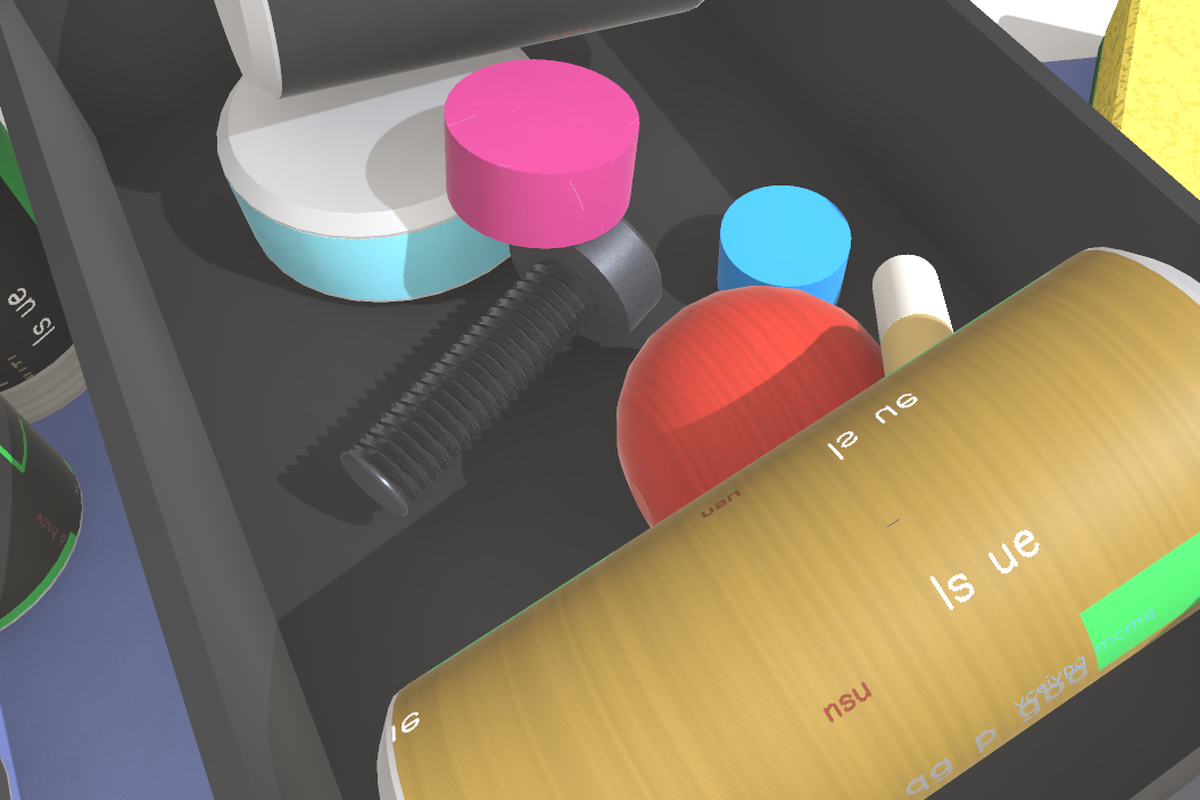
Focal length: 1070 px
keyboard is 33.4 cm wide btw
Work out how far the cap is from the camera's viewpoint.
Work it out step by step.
Physical size ≈ 4.2 cm
Endpoints: (445, 154), (635, 154)
Size in the image = 635 - 445 = 190 px
Depth = focal length * physical size / size in the image = 1070 * 4.2 / 190 = 23.7 cm
